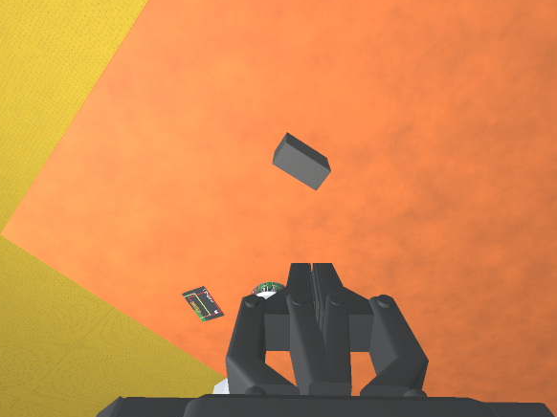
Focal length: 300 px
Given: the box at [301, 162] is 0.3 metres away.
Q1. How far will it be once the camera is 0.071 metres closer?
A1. It works out to 0.229 metres.

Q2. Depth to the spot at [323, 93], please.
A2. 0.312 metres.

